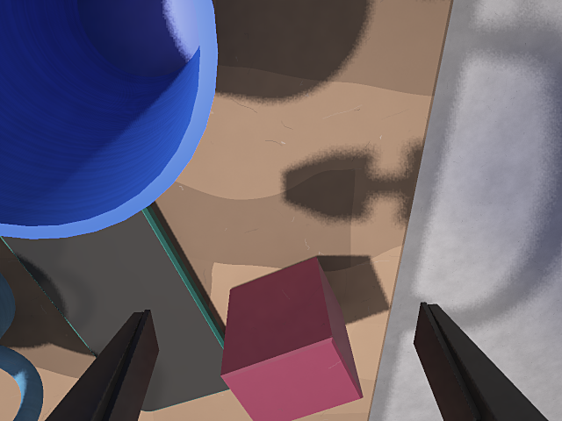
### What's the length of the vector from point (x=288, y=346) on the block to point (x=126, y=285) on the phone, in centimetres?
9.3 centimeters

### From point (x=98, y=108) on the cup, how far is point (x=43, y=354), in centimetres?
17.7 centimeters

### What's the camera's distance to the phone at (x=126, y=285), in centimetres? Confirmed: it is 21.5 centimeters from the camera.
21.5 centimeters

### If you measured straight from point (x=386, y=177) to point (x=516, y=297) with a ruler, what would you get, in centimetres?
100.8 centimeters

